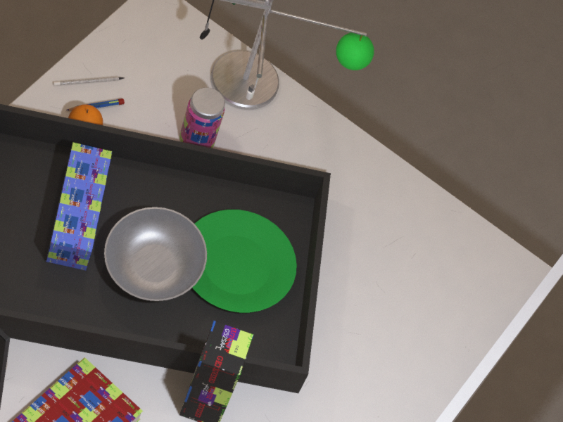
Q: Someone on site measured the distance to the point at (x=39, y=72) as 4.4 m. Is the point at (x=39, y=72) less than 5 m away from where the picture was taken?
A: yes
